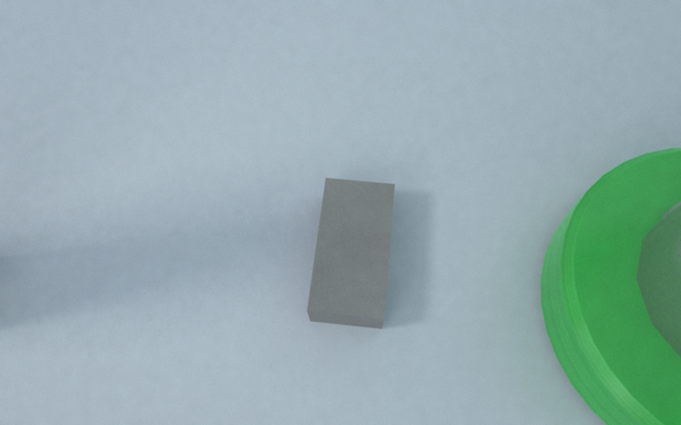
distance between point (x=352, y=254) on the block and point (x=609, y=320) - 109 mm.
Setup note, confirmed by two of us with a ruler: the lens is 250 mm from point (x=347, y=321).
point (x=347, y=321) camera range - 250 mm.
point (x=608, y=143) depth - 296 mm.
